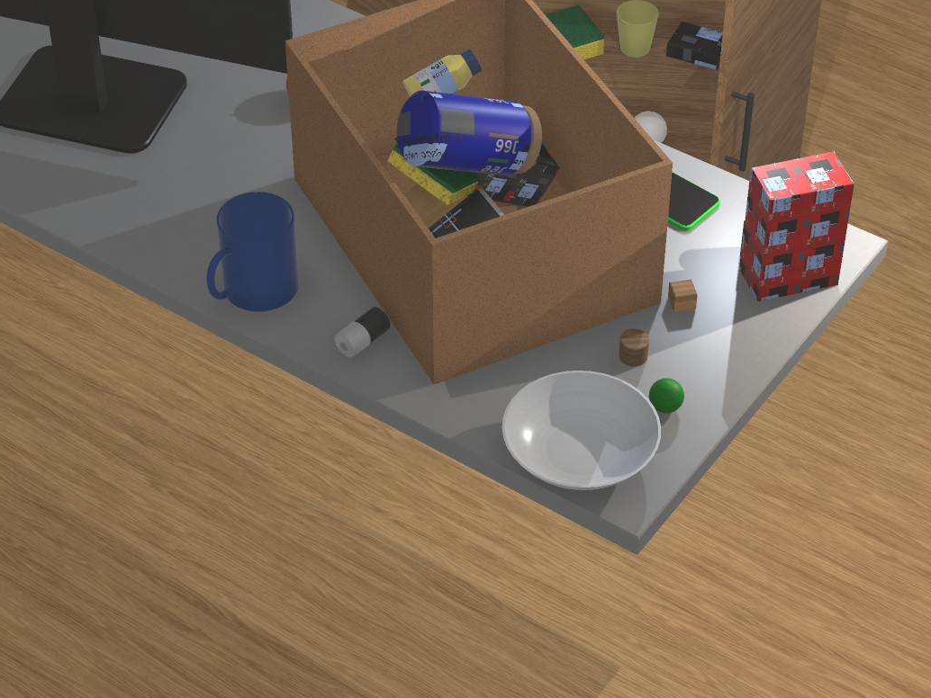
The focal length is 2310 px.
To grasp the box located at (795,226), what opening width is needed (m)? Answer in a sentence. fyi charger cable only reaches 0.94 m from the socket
Edge to edge, the box located at (795,226) spans 0.1 m.
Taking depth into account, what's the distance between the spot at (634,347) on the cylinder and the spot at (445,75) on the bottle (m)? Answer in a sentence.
The Euclidean distance from the spot at (634,347) on the cylinder to the spot at (445,75) on the bottle measures 0.4 m.
